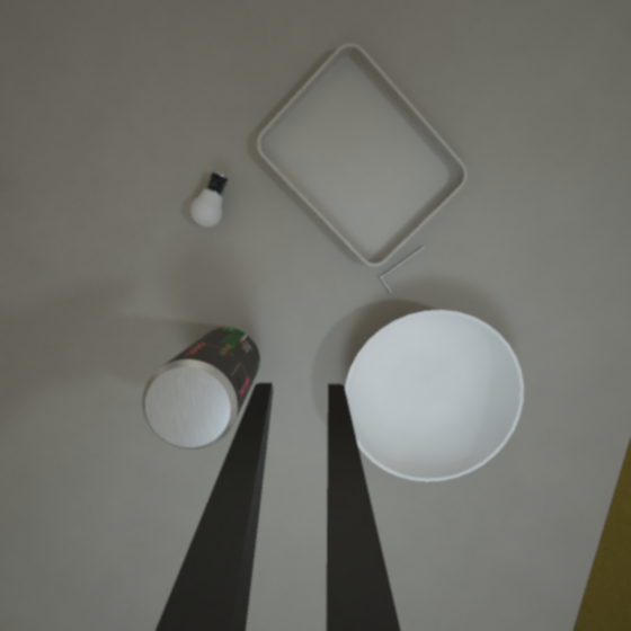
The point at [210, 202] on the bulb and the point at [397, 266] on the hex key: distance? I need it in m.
0.183 metres
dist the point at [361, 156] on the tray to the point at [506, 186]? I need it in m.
0.142 metres
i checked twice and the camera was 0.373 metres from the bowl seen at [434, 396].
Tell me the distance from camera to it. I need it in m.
0.373 metres
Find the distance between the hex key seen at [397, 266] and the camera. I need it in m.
0.352 metres
